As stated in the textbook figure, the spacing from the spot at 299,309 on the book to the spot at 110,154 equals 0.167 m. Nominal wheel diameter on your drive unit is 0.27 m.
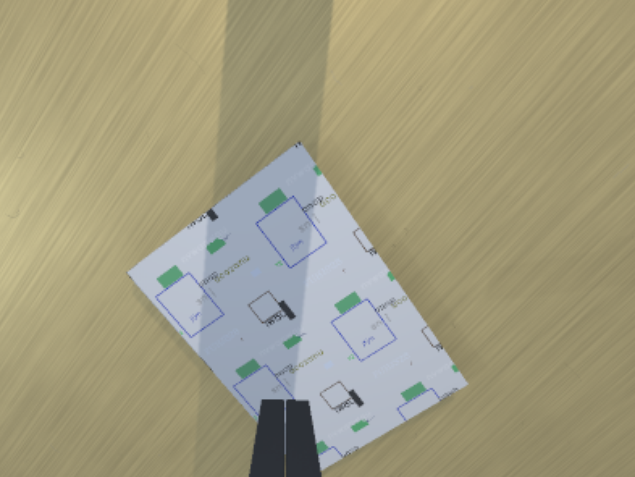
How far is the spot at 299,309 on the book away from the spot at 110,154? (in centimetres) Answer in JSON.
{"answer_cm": 16.7}
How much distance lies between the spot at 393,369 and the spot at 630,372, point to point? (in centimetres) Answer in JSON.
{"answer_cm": 19.2}
